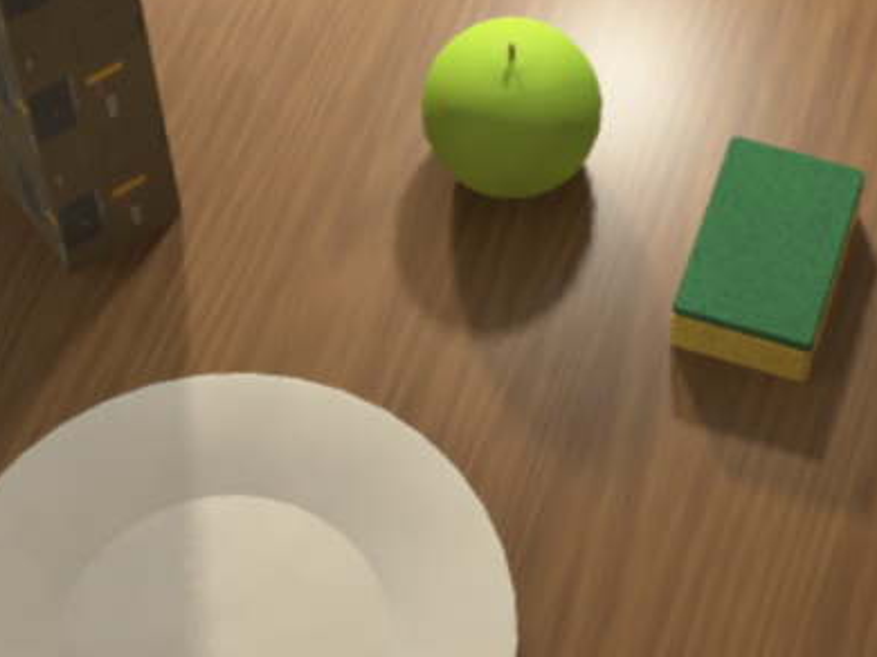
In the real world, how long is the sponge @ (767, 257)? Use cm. around 9.4 centimeters
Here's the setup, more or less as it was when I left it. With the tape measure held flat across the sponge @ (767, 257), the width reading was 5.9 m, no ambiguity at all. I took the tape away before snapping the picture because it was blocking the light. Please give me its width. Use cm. I think there's been a mix-up: it looks like 5.9 centimeters, not 5.9 m.
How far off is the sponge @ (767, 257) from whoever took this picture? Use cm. around 108.6 centimeters
